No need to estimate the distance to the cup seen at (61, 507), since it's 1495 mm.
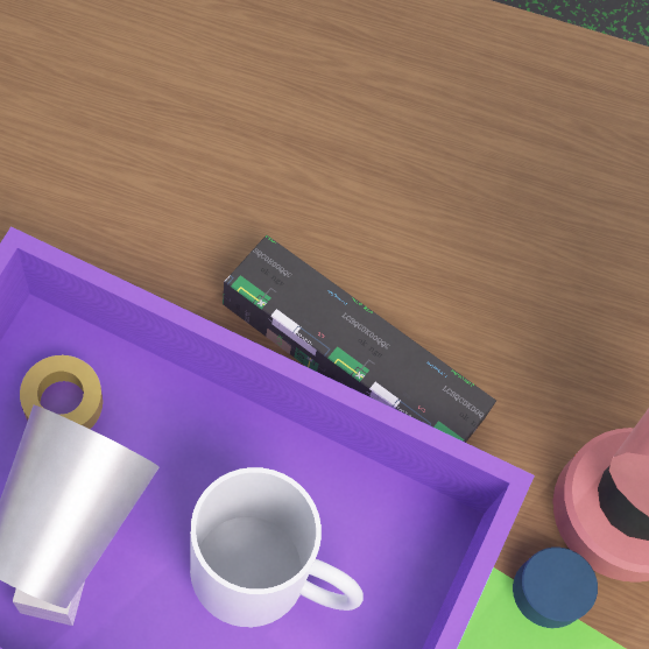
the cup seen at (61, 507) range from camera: 1495 mm
